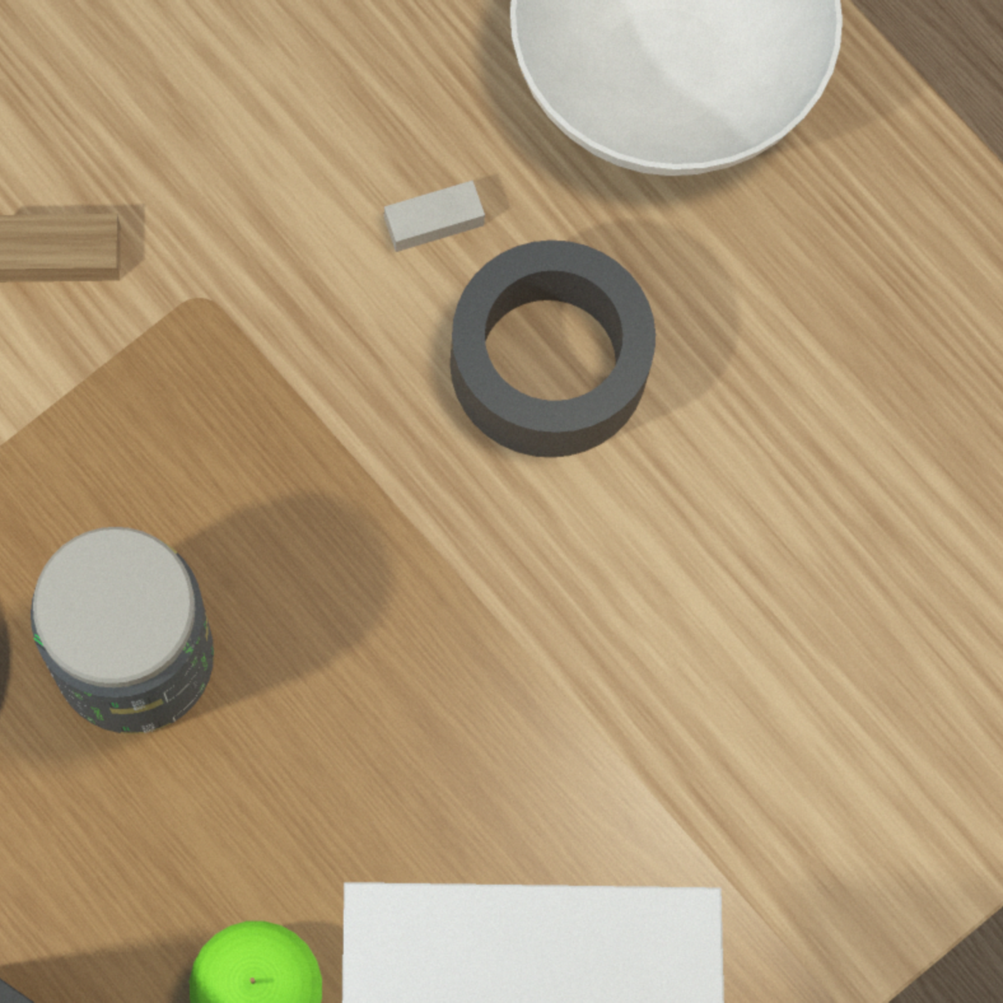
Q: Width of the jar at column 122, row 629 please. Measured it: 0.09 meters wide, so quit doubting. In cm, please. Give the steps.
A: Real size = 9.0 cm (as stated)
Answer: 9.0 cm
